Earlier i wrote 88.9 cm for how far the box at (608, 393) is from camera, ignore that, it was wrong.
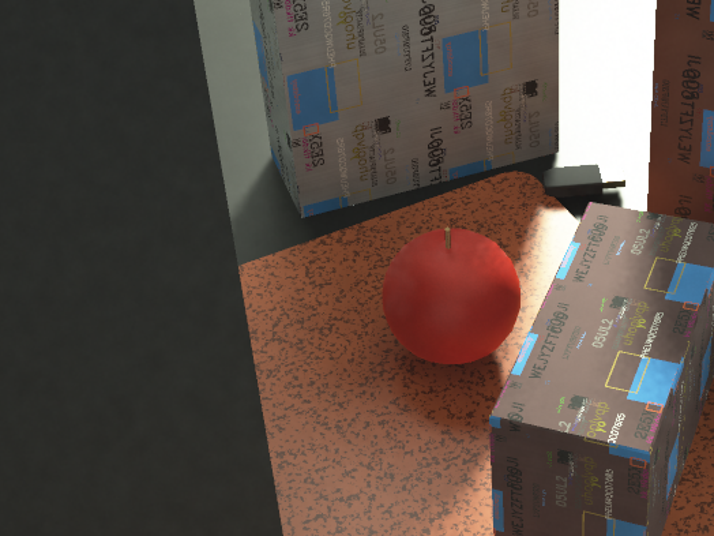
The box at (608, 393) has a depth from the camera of 59.5 cm.
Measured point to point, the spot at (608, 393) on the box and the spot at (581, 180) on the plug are 23.6 cm apart.
